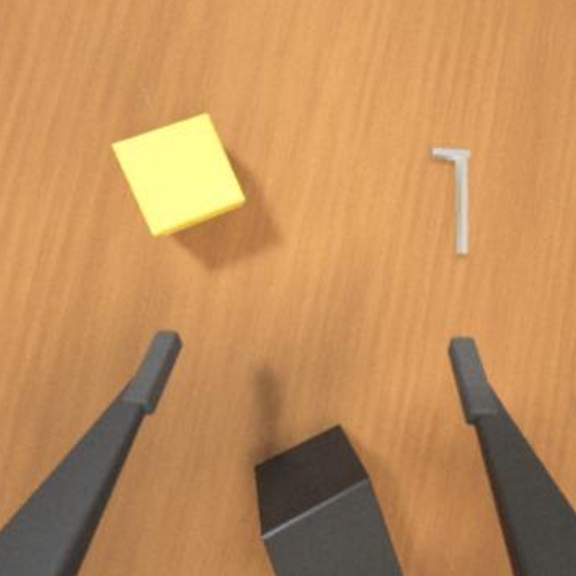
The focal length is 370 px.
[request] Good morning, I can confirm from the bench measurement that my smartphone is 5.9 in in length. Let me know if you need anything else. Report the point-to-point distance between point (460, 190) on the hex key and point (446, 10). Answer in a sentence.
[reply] The Euclidean distance from point (460, 190) on the hex key to point (446, 10) measures 4.2 in.
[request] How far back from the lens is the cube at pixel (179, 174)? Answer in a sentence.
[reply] Along the camera's viewing axis, the cube at pixel (179, 174) is 5.6 in out.
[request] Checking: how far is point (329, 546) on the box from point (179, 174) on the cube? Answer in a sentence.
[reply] Taking depth into account, point (329, 546) on the box and point (179, 174) on the cube are 6.3 in apart.
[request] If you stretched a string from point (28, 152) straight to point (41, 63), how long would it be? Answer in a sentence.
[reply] The 3D distance between point (28, 152) and point (41, 63) comes to 1.6 in.
